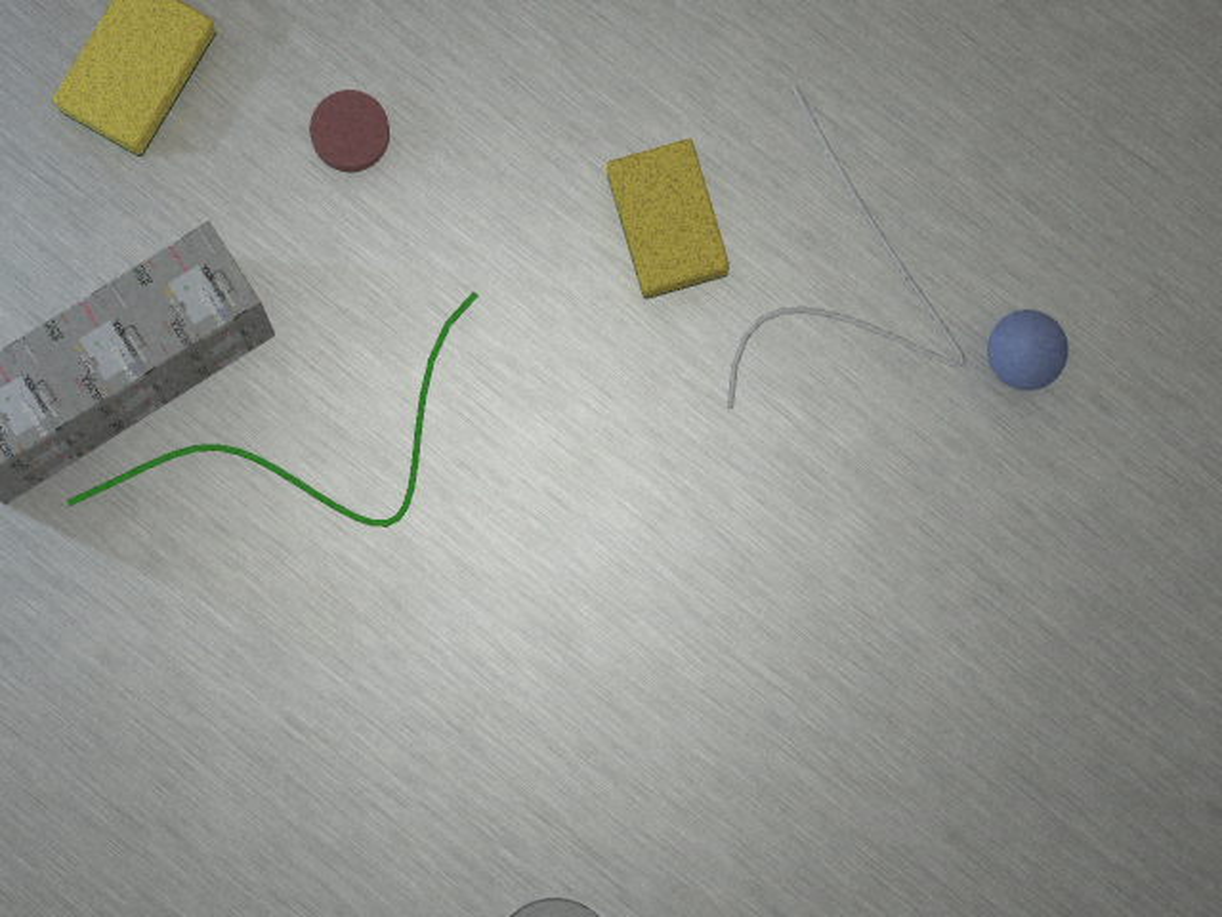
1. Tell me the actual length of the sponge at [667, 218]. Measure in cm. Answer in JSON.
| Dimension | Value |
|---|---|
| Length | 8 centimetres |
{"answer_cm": 8}
